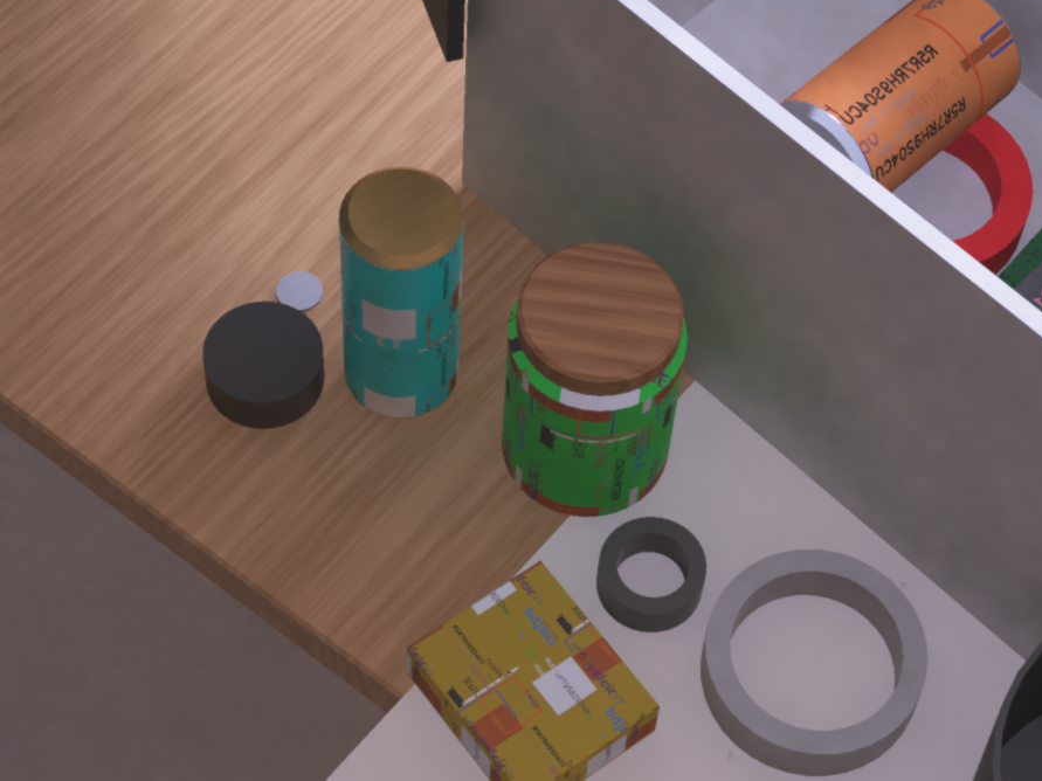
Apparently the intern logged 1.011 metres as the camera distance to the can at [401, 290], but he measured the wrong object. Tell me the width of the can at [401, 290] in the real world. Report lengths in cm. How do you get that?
Depth ≈ 114.4 cm
Endpoints: (342, 292), (460, 292)
Size in pixels = 460 - 342 = 118 px
Focal length ≈ 2630 px
Physical size = depth × size in pixels / focal length = 114.4 × 118 / 2630 = 5.1 cm
